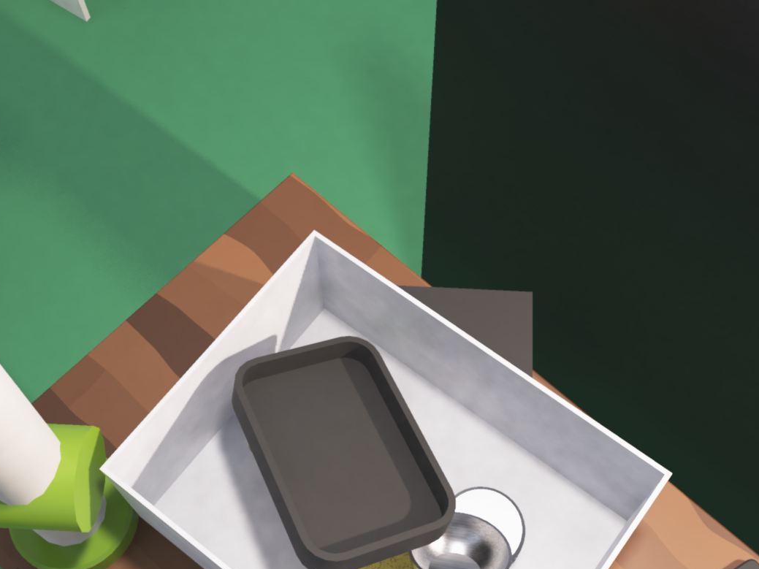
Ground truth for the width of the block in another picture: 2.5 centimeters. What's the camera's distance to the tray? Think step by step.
True size ~ 15.2 cm
Opposite edges: (266, 483), (414, 419)
Apparent size = sqrt((414 - 266)**2 + (483 - 419)**2) = 161 px
Focal length ~ 1080 px
Depth = focal length * true size / apparent size = 1080 * 15.2 / 161 = 102.0 cm
